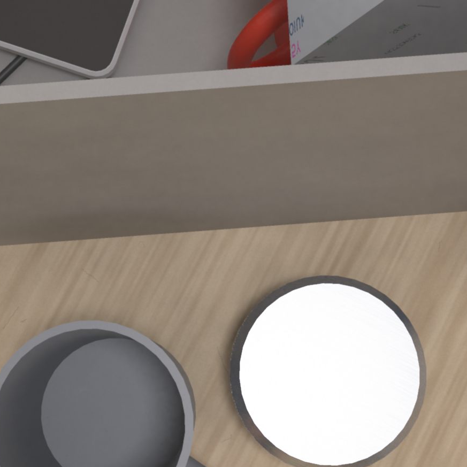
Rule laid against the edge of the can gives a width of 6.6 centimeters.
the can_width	6.6 centimeters
